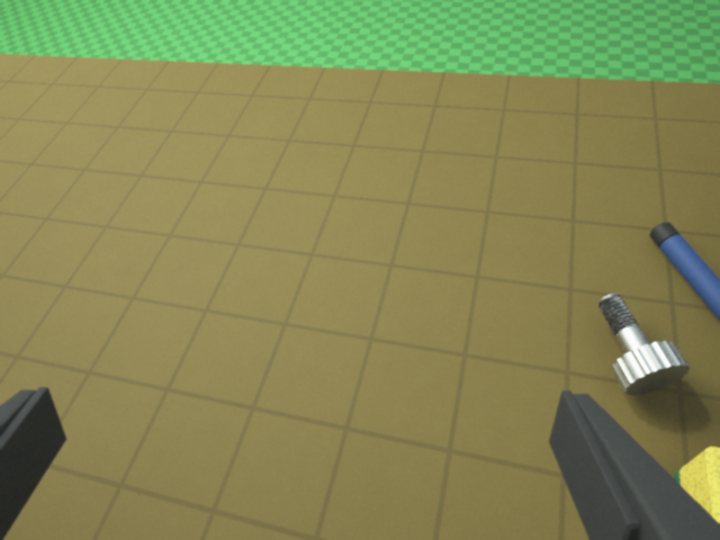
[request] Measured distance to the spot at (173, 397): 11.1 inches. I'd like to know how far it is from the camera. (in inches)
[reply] 11.1 inches
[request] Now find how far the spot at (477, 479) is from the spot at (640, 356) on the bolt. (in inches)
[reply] 3.6 inches
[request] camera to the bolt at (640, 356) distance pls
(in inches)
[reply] 9.3 inches
